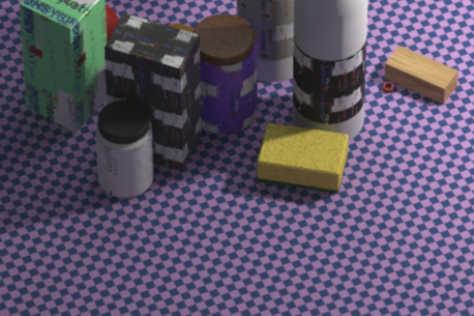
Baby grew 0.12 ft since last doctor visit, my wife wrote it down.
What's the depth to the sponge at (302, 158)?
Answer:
14.4 ft.
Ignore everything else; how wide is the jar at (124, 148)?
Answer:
0.2 ft.
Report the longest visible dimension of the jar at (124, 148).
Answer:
0.4 ft.
